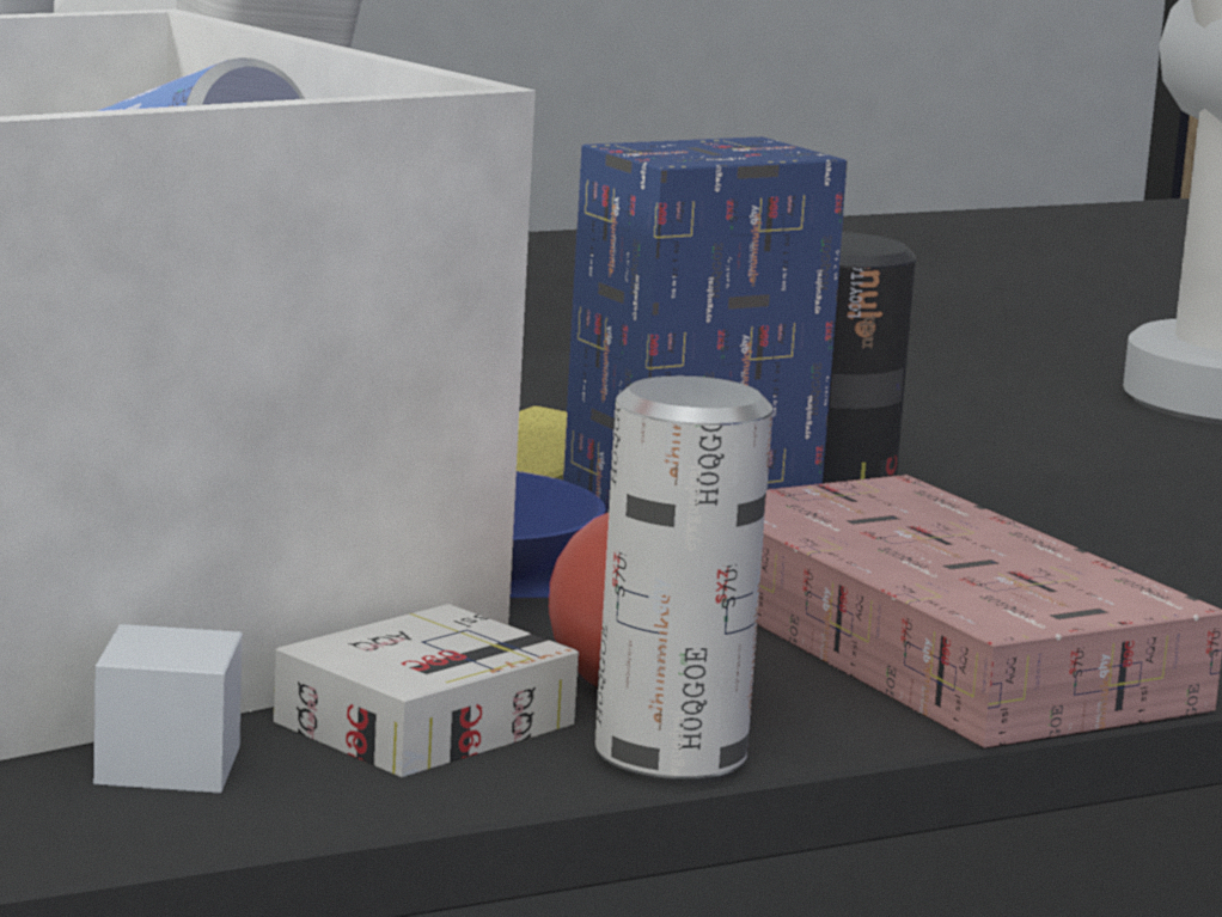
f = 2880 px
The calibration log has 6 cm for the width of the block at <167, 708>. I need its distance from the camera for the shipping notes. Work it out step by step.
Actual span = 6.0 cm (given)
Endpoints: (96, 704), (239, 713)
Apparent span = √((239 - 96)² + (713 - 704)²) = 143 px
Depth = focal length × actual span / apparent span = 2880 × 6.0 / 143 = 120.8 cm
